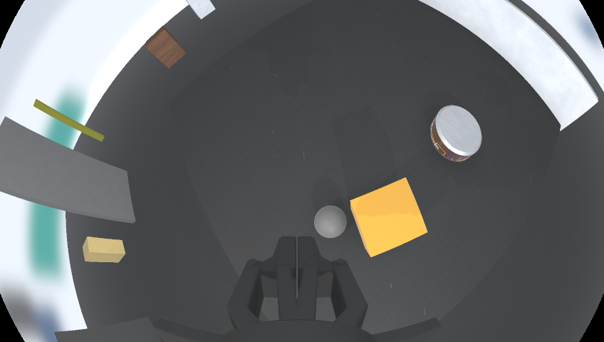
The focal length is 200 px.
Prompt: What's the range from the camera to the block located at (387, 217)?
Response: 177 millimetres

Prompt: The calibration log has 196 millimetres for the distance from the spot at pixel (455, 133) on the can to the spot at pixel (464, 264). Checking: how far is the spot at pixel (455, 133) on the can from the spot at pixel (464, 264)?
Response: 196 millimetres

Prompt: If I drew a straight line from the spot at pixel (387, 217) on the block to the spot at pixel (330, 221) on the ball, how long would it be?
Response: 80 millimetres

